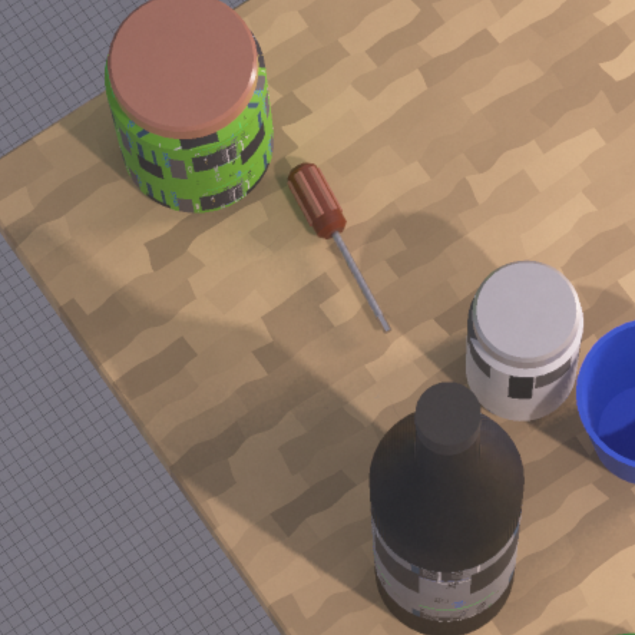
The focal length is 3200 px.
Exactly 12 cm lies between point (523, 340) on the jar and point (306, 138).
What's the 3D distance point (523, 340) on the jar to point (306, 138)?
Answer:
12 cm
